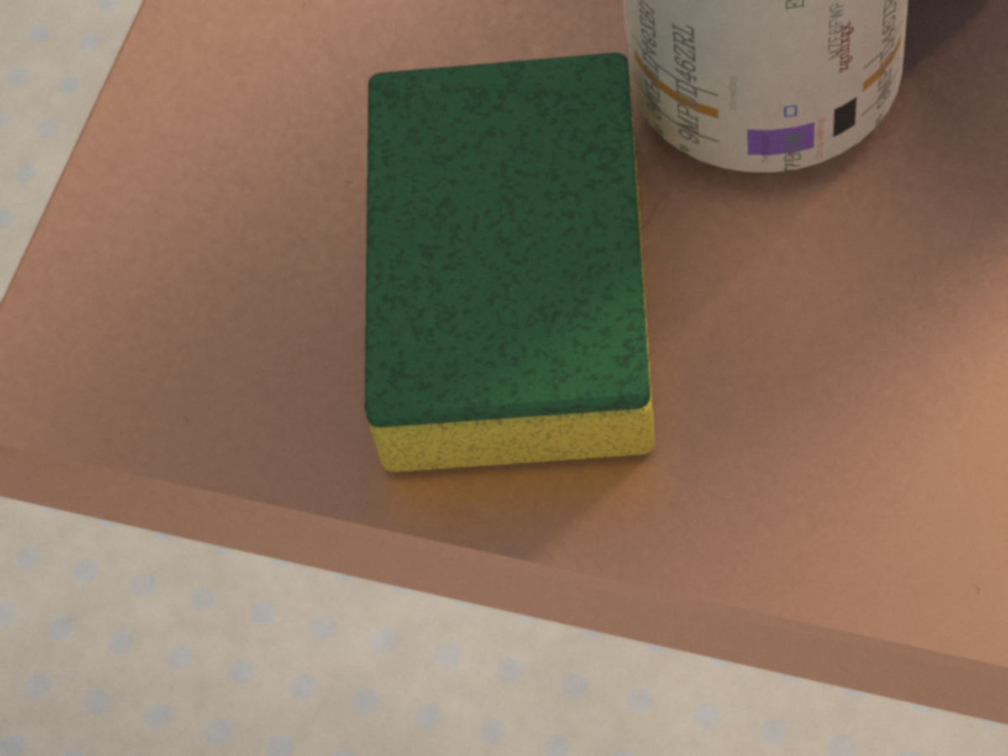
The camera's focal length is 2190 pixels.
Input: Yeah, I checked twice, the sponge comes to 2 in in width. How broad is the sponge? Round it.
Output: 2 in
